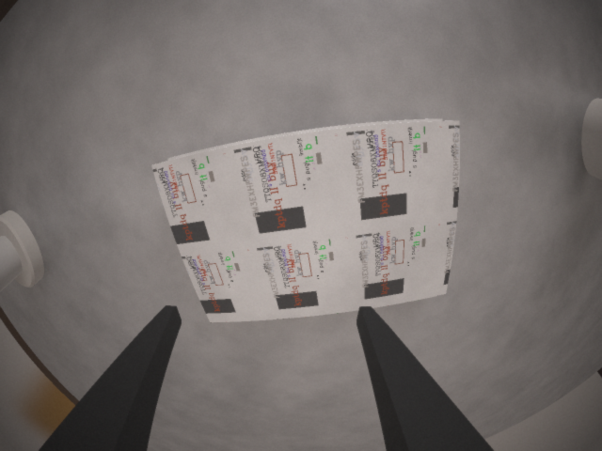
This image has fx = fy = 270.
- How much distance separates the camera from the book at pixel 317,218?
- 142 millimetres
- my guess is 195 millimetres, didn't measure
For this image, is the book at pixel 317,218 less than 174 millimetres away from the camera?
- yes
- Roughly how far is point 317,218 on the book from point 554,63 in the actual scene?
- 222 millimetres
